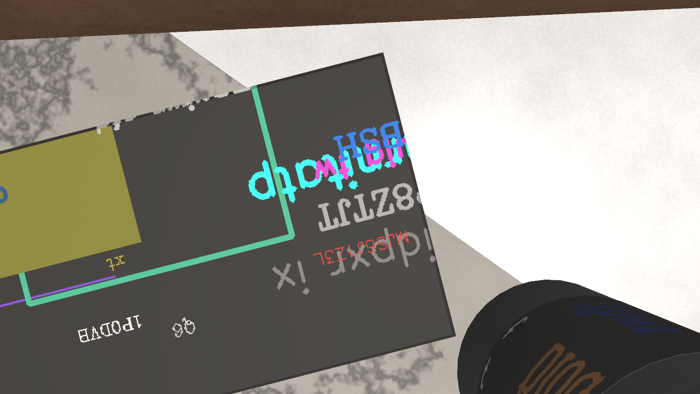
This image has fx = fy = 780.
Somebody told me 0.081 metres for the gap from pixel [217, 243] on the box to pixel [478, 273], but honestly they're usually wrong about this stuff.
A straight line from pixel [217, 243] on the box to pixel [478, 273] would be 0.107 metres long.
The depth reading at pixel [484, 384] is 0.207 metres.
